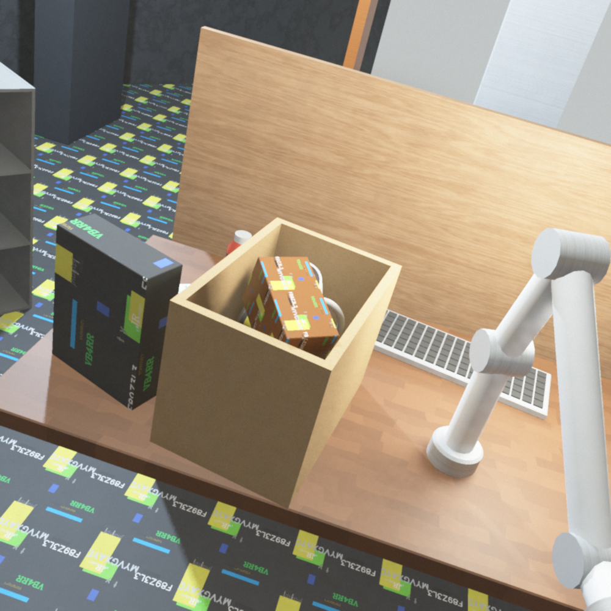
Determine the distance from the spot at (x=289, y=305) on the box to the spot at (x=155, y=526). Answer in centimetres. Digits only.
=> 108.1
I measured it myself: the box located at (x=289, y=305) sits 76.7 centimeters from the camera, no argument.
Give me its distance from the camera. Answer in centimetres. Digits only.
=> 76.7
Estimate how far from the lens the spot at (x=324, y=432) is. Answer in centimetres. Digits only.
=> 87.5
